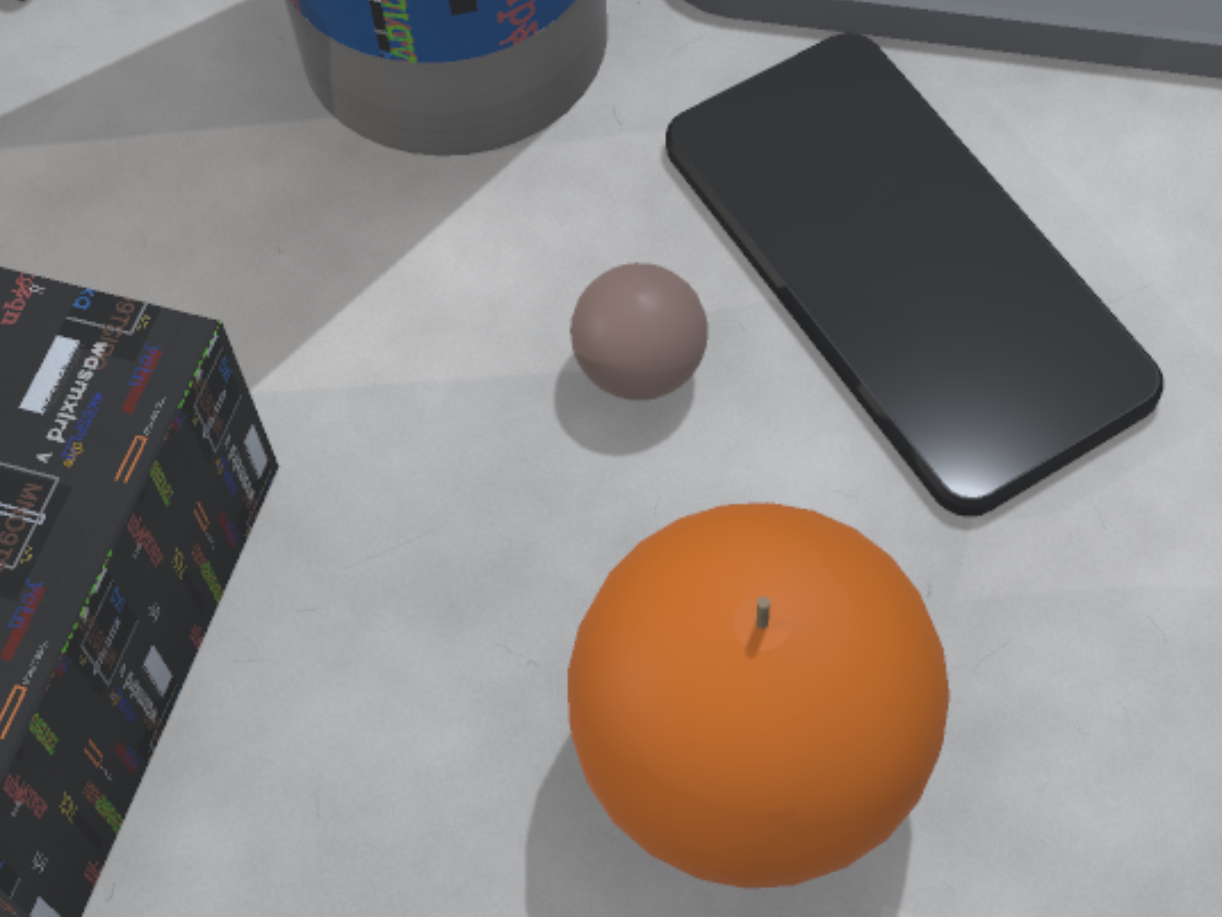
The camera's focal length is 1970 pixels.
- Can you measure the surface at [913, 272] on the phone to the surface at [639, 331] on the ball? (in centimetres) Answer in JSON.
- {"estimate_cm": 8.1}
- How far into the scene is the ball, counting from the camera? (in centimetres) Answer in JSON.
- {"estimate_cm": 47.7}
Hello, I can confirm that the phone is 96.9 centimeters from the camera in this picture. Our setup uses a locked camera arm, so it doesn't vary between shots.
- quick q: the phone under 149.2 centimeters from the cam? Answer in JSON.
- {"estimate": true}
